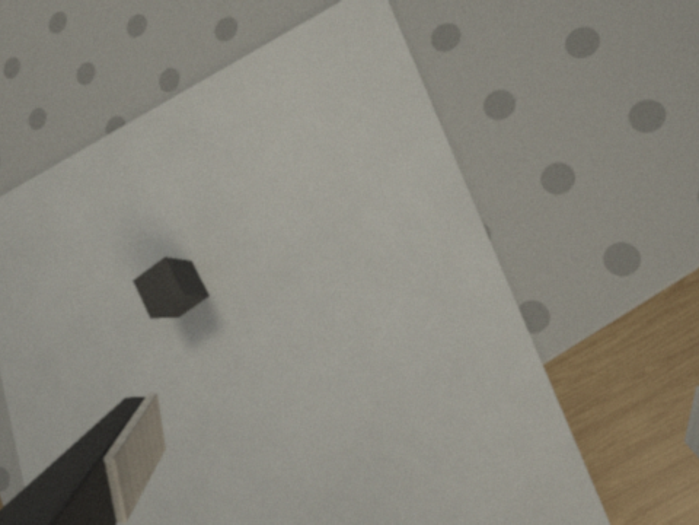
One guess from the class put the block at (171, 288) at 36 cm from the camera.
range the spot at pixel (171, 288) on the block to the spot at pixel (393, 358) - 15.1 cm
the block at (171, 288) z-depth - 34.6 cm
